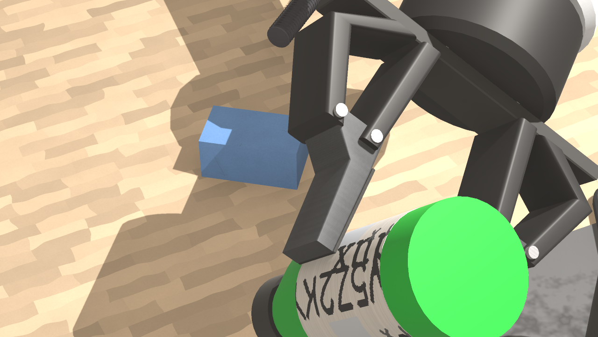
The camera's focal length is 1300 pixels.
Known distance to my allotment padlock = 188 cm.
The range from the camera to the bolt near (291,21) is 80 cm.
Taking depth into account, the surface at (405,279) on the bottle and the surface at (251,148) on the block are 35 cm apart.
